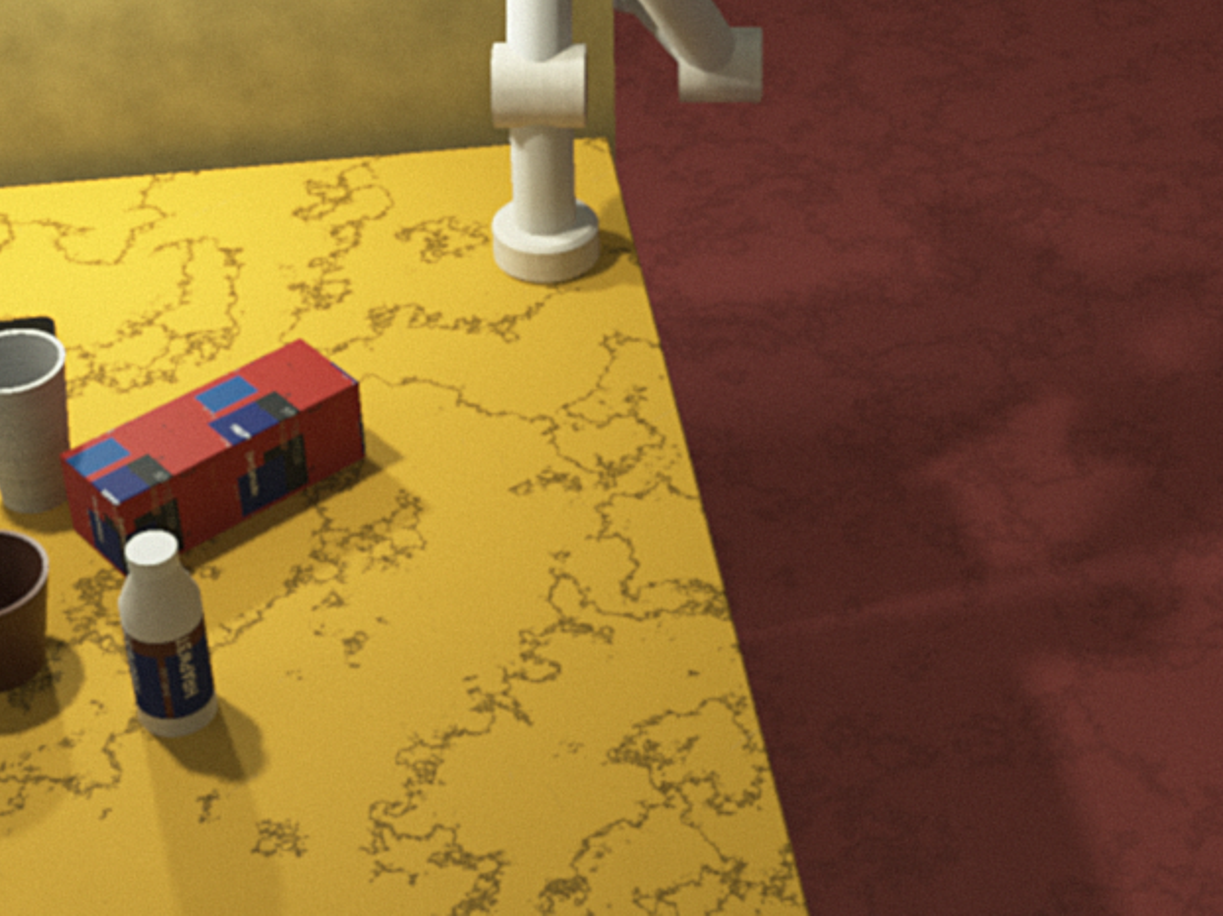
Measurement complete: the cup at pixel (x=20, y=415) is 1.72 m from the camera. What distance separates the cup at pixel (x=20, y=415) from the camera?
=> 1.72 m
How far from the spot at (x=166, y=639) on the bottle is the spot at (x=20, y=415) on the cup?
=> ~0.26 m
